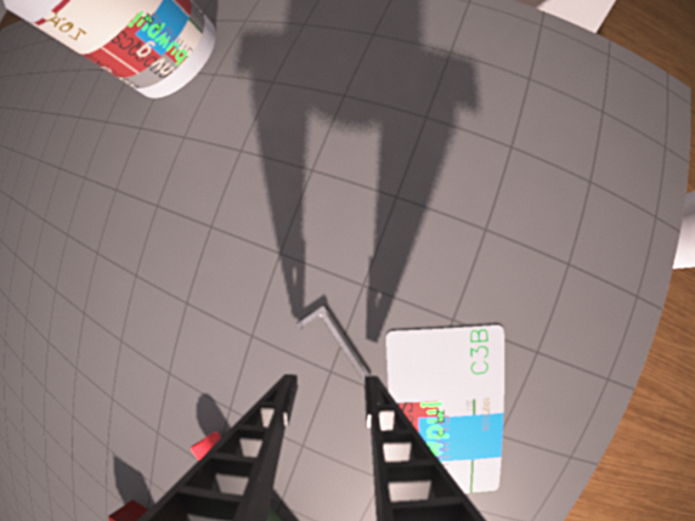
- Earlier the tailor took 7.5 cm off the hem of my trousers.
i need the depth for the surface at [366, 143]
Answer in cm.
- 16.8 cm.
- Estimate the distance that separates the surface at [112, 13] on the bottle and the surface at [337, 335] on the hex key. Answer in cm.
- 19.6 cm.
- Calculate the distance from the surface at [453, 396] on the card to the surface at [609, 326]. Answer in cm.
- 8.5 cm.
